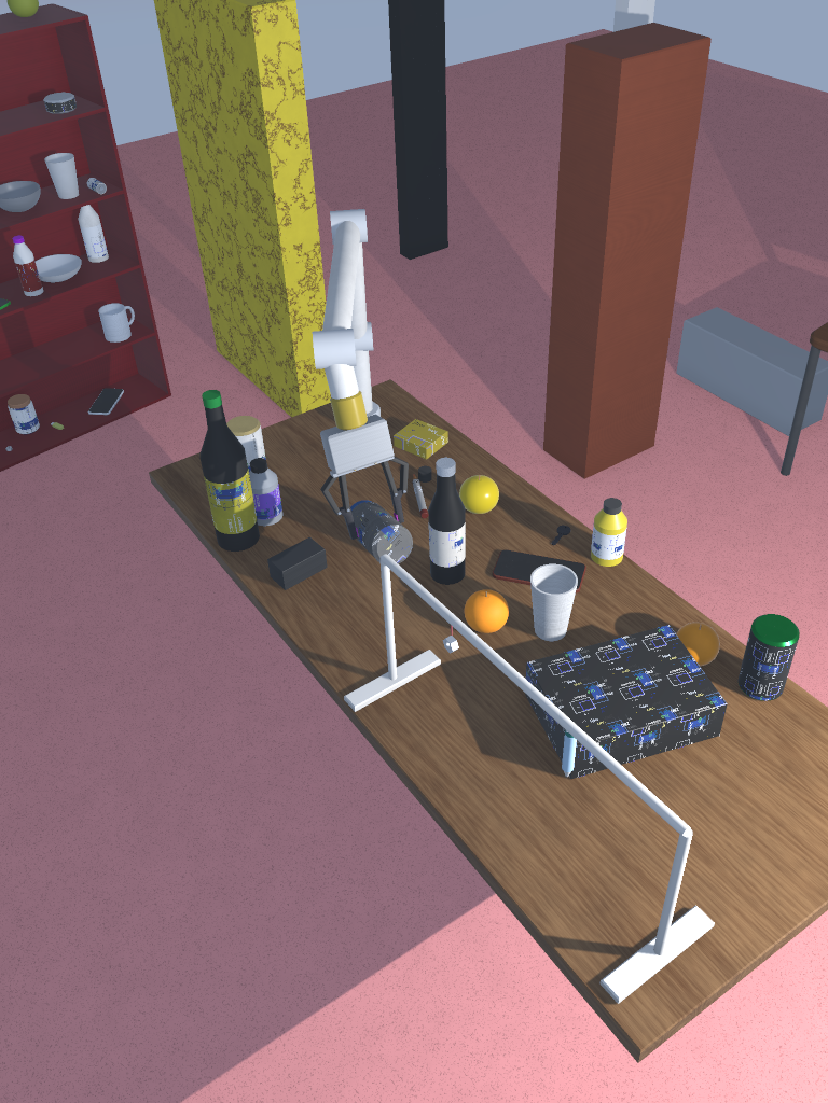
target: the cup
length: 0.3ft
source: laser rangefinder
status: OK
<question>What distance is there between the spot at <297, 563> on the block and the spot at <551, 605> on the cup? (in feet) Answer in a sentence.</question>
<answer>The direct distance between the spot at <297, 563> on the block and the spot at <551, 605> on the cup works out to 1.1ft.</answer>
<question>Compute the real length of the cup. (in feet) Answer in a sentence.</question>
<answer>Along its longest axis, the cup measures 0.3ft.</answer>
